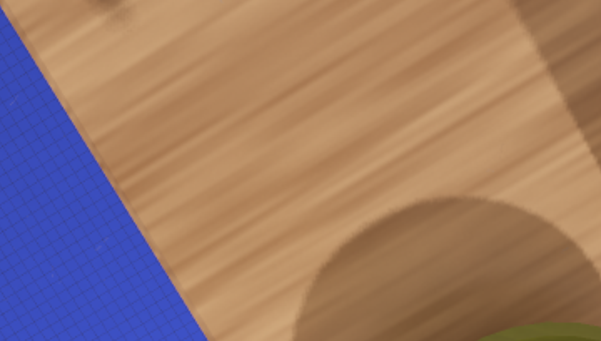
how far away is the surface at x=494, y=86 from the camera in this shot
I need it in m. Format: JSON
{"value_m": 0.187}
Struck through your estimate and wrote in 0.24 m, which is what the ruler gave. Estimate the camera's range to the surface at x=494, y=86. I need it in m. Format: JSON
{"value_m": 0.24}
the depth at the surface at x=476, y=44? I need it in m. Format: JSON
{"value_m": 0.239}
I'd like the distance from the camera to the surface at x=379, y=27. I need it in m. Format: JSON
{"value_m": 0.237}
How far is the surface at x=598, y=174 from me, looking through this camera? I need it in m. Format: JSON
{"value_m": 0.243}
